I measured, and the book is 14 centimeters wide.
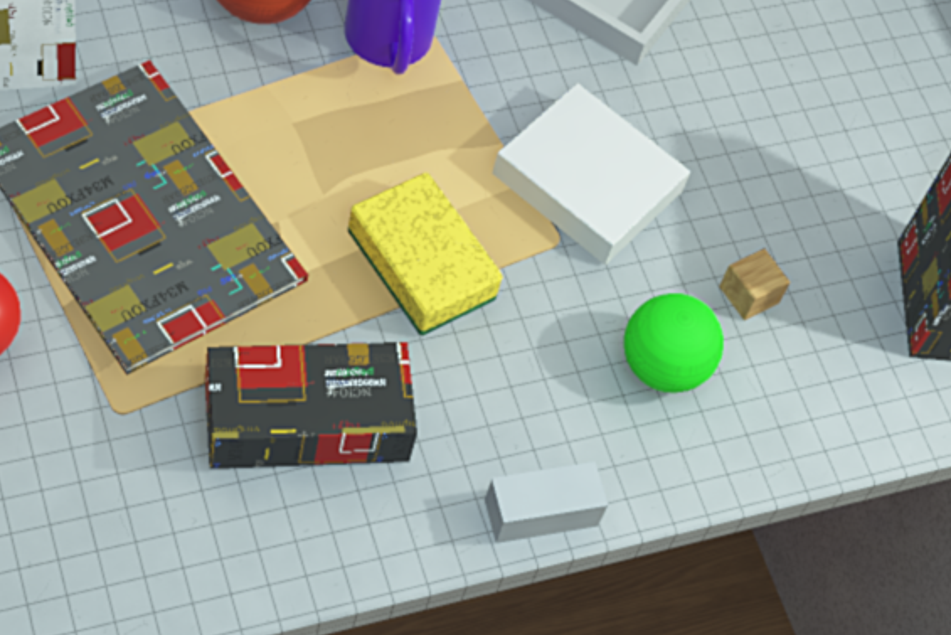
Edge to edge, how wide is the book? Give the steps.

Real size = 14.0 cm, as given
So the width is 14.0 cm.
